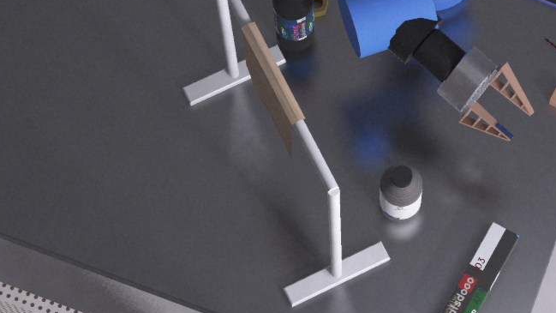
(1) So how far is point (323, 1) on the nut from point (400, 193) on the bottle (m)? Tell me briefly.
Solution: Around 0.37 metres.
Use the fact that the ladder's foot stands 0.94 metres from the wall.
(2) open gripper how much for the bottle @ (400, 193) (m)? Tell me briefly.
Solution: Something like 0.06 metres.
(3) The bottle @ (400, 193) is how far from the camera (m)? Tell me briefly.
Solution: It's roughly 2.61 metres from the lens.
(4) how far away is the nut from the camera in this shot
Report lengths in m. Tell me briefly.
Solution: About 2.81 metres.
